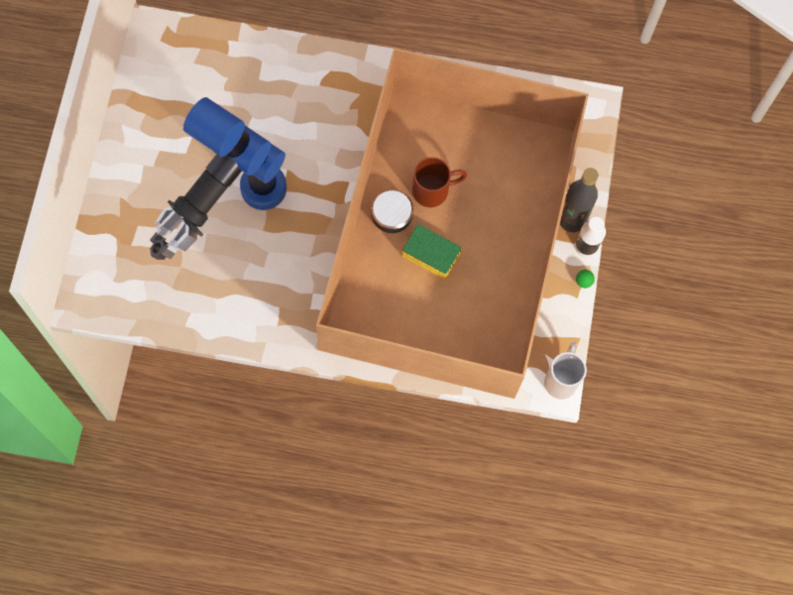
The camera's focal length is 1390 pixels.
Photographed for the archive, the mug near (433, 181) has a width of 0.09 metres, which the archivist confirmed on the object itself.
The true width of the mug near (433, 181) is 0.09 metres.
